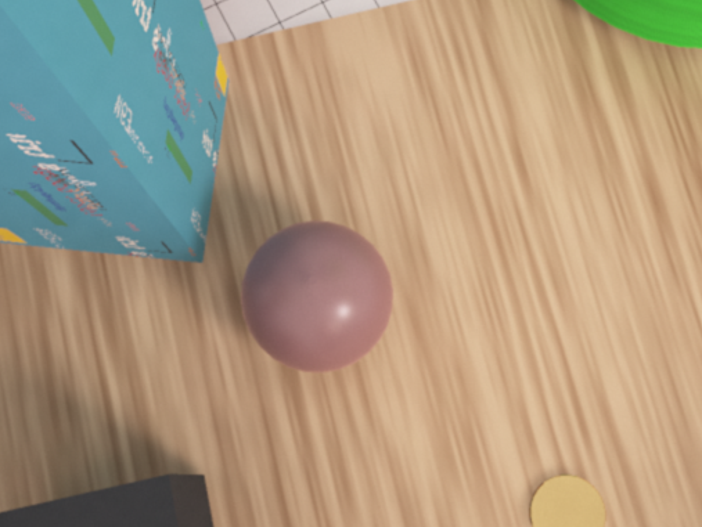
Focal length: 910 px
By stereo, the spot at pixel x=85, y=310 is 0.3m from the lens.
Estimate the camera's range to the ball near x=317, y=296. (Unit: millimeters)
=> 253 millimeters
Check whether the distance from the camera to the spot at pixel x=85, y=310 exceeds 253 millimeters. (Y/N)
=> Y
